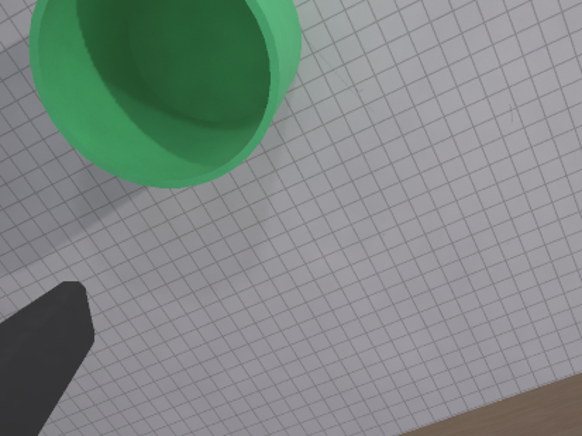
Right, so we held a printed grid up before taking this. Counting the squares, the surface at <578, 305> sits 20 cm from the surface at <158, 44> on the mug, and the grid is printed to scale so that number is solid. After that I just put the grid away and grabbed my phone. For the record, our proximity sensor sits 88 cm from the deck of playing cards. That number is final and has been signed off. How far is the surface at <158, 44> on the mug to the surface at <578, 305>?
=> 20 cm.
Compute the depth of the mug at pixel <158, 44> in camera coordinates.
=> About 21 cm.
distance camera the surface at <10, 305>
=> About 26.8 cm.
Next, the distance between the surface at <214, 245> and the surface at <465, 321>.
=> About 11.3 cm.
